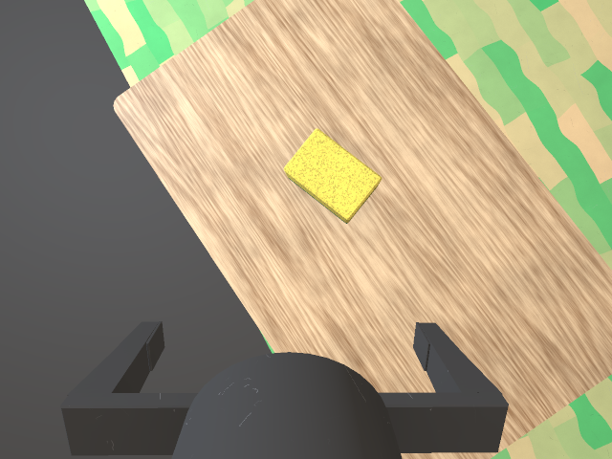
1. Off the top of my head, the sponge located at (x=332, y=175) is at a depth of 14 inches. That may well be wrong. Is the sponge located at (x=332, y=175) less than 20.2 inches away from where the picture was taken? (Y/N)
Y
